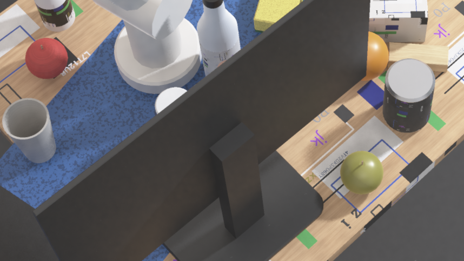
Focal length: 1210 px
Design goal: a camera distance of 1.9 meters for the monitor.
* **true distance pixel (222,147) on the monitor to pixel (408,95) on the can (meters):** 0.35
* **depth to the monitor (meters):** 1.53
